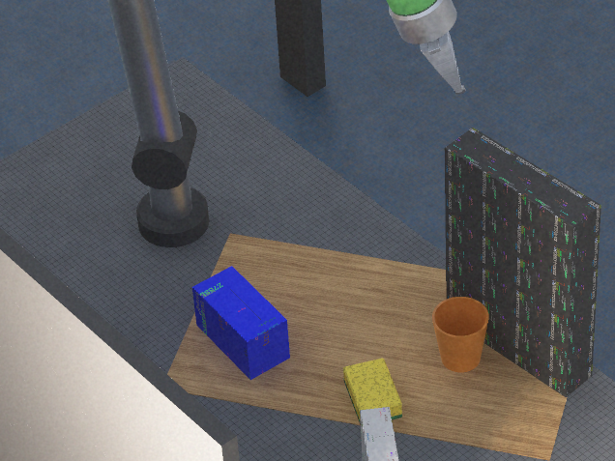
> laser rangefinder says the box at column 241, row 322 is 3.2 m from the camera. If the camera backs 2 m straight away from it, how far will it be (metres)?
5.2 m
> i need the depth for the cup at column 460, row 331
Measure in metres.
around 3.25 m
